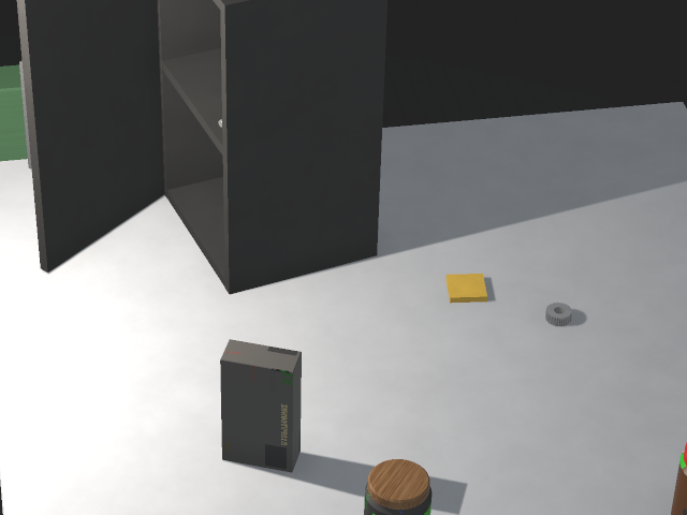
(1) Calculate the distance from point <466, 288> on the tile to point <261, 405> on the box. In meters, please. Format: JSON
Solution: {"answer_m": 0.44}
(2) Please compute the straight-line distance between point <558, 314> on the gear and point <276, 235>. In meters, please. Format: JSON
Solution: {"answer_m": 0.38}
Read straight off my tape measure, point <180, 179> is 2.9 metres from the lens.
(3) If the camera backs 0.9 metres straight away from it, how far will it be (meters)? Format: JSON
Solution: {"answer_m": 3.8}
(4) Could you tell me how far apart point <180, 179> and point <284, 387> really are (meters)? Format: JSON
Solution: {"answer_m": 0.6}
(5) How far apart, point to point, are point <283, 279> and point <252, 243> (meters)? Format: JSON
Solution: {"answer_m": 0.09}
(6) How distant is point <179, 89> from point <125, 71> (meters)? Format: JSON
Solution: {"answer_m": 0.08}
